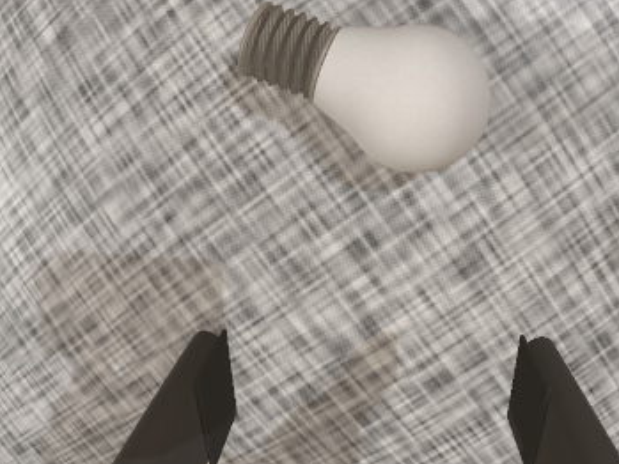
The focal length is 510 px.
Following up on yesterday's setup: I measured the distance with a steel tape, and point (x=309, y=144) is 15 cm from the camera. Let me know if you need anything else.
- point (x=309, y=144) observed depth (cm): 15
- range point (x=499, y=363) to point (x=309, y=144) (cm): 9
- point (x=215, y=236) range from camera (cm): 16
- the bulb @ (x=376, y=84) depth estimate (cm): 11
